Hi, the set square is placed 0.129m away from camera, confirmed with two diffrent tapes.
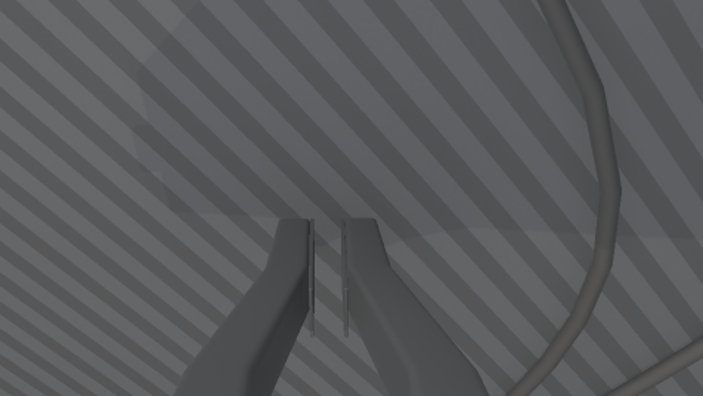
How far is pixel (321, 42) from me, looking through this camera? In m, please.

0.147m.

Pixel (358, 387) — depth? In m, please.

0.217m.

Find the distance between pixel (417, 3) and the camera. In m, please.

0.141m.

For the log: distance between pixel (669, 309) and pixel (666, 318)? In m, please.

0.003m.

